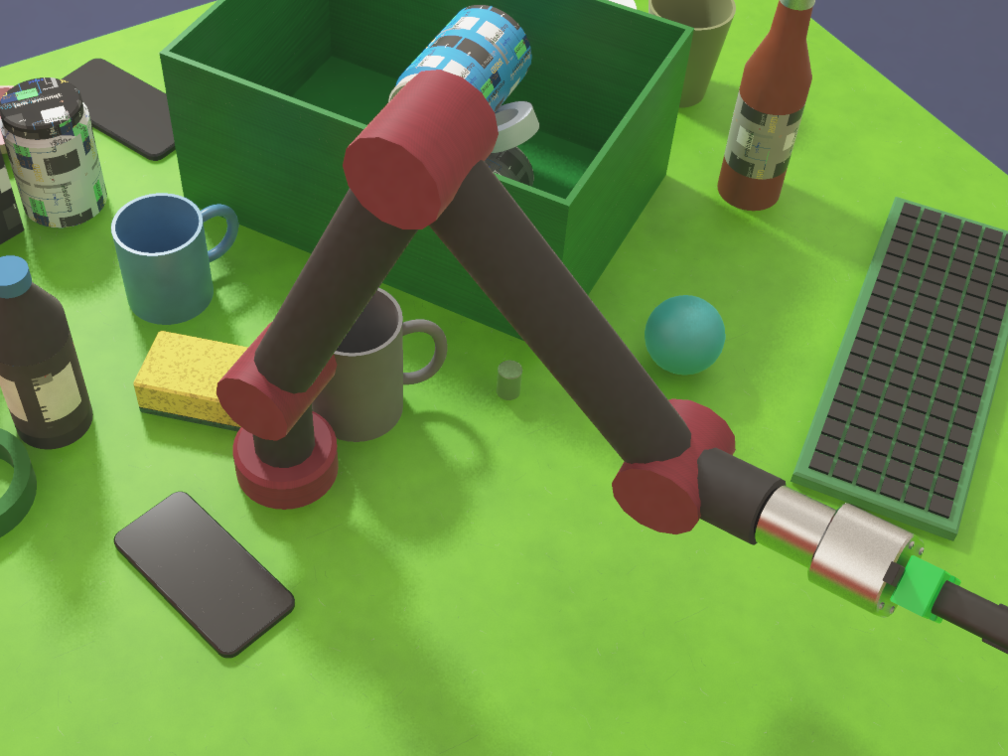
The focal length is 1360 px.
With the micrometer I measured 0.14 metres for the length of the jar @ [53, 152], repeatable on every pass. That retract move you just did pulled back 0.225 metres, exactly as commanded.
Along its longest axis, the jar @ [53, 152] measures 0.14 metres.
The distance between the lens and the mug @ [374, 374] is 1.093 metres.
